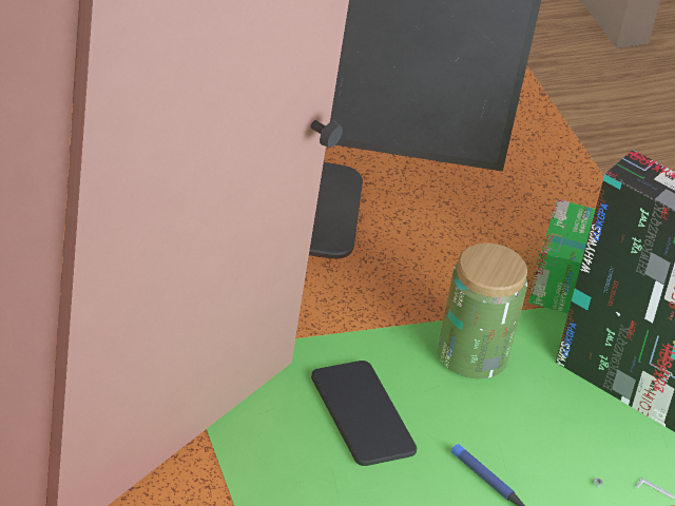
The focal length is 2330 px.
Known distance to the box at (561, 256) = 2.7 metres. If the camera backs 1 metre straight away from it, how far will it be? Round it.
Going by the figure you gave, it's 3.7 metres.
